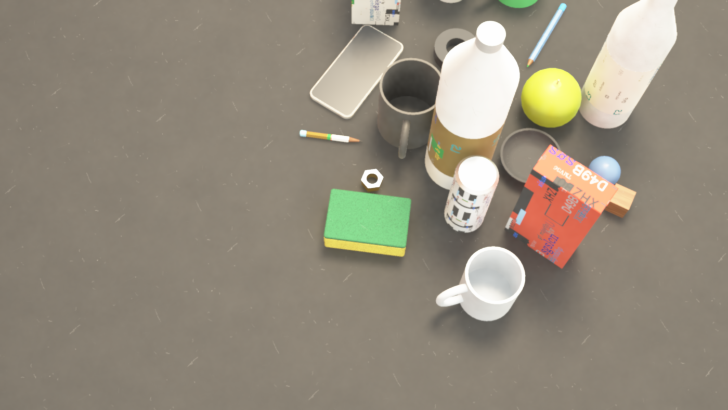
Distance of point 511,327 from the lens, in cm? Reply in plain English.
Looks like 110.3 cm.
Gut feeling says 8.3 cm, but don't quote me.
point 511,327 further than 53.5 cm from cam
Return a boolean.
True
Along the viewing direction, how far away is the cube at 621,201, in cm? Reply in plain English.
Estimated at 114.3 cm.
